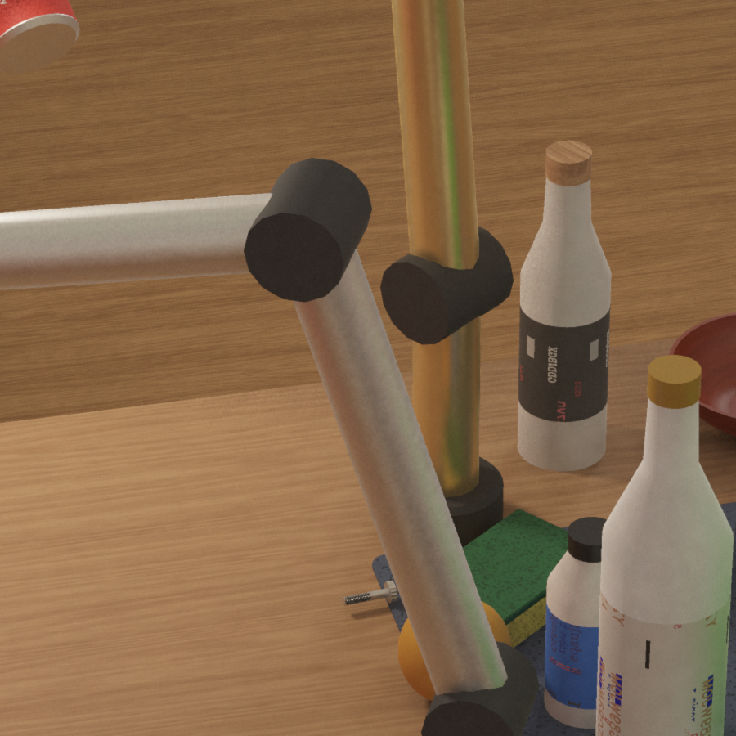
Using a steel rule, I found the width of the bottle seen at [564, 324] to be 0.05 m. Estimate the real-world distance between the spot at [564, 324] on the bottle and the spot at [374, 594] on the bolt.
It comes to 0.19 m.
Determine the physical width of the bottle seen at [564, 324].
According to the information above, 0.05 m.
